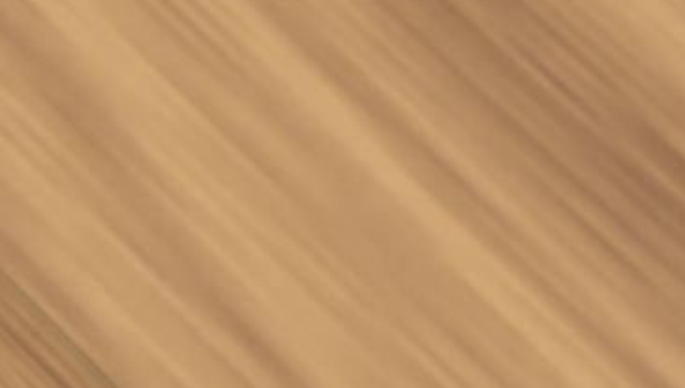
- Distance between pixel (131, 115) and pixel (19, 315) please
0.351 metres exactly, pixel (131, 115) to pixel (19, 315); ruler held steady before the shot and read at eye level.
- 0.351 metres
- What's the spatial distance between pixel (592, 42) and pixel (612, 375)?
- about 0.045 metres
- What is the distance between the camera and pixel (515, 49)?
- about 0.316 metres
